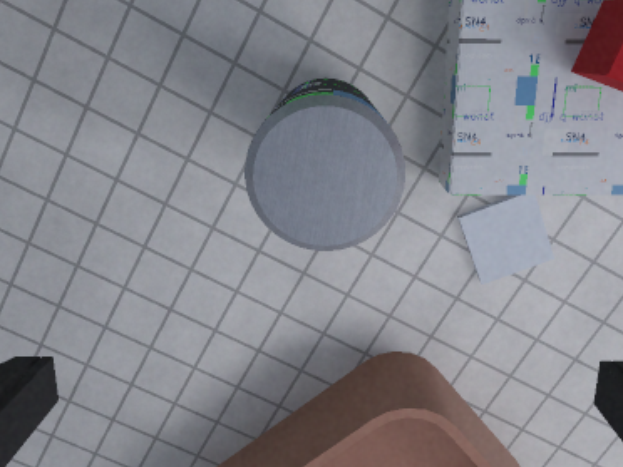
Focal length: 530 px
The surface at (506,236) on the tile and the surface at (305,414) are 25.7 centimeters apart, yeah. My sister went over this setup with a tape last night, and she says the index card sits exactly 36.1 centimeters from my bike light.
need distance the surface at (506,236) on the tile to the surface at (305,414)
25.7 centimeters
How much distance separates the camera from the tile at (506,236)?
Around 47.1 centimeters
